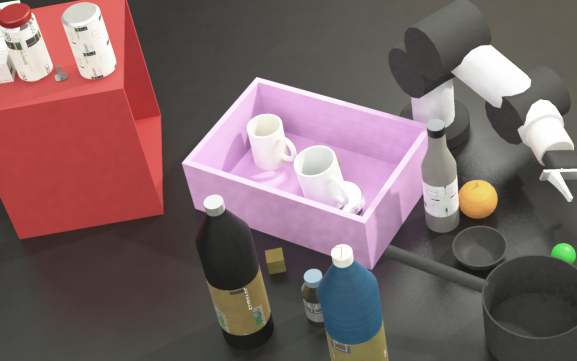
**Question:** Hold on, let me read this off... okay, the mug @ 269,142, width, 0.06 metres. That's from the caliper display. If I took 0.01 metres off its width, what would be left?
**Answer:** 0.05 metres

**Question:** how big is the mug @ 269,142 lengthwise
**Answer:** 0.09 metres

